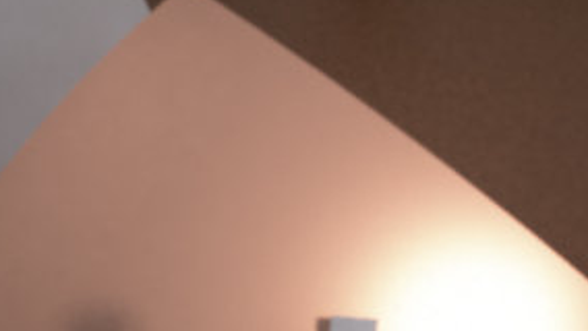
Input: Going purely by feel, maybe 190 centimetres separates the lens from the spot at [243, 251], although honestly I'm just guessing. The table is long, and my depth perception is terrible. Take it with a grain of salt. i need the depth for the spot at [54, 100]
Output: 54.1 centimetres.
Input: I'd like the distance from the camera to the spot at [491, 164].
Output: 121 centimetres.
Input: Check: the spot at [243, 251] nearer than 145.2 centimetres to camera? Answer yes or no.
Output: Yes.
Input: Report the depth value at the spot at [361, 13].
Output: 142.3 centimetres.
